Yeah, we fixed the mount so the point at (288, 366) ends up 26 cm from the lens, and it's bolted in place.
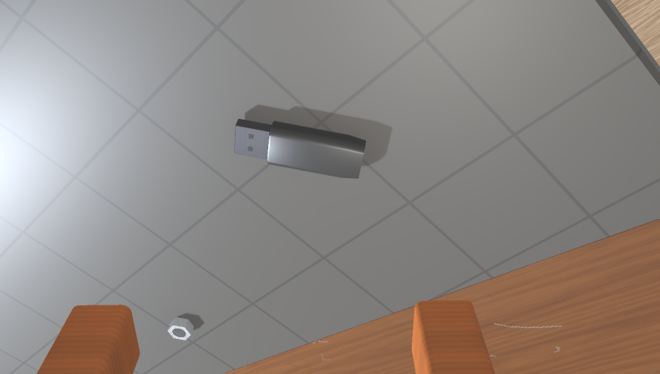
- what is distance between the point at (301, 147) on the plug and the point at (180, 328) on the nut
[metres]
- 0.107 m.
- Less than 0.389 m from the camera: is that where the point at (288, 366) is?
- Yes.
